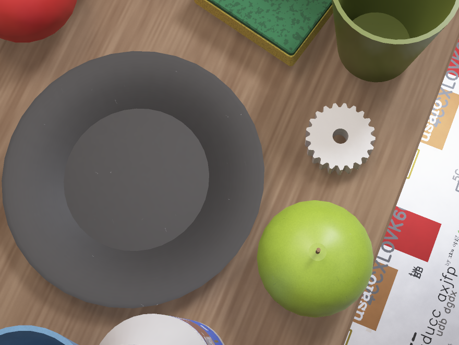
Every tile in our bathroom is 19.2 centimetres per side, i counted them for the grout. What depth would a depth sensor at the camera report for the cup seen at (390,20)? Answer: 51.7 centimetres
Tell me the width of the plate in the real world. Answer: 18.2 centimetres
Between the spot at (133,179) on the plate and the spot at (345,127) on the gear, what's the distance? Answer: 15.5 centimetres
